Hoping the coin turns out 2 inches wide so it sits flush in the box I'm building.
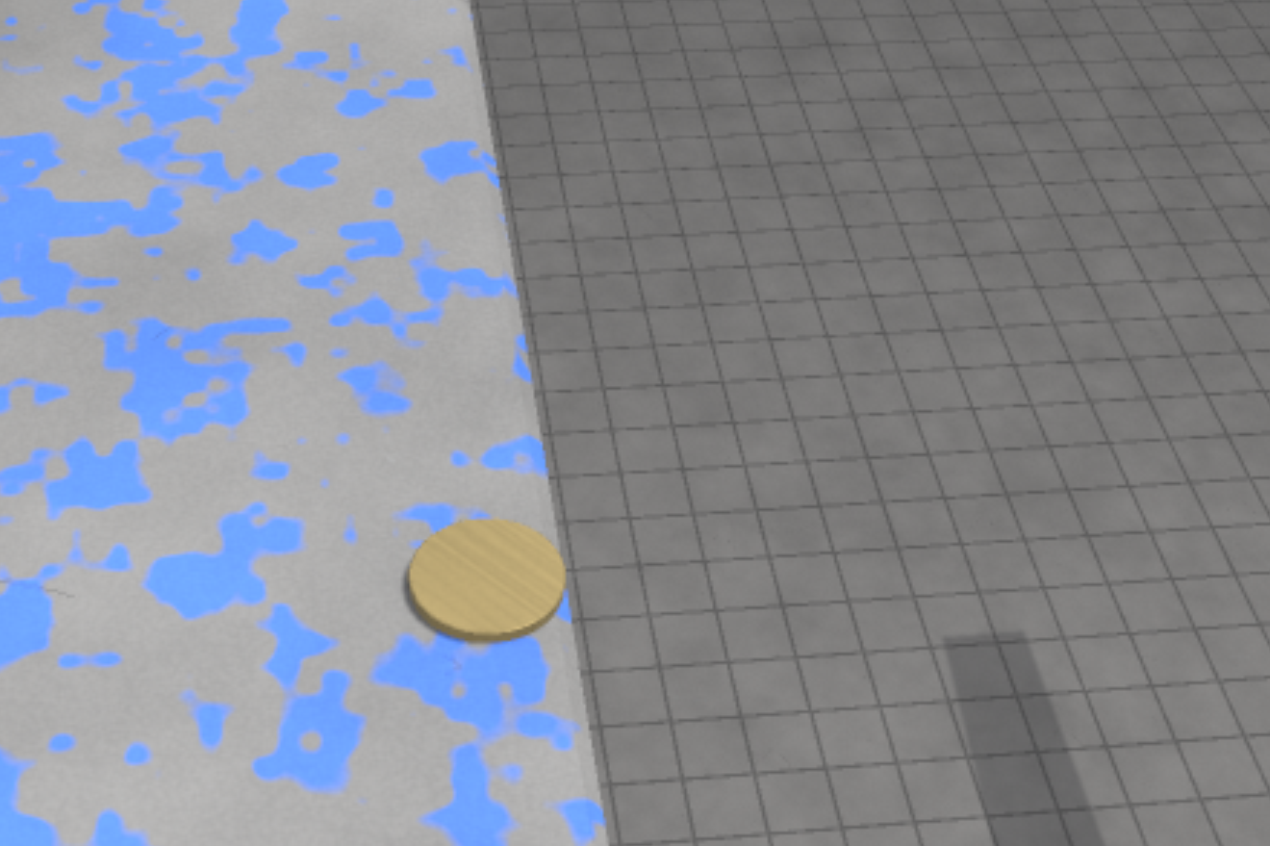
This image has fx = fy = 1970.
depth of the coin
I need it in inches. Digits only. 9.4
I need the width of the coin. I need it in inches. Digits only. 0.7
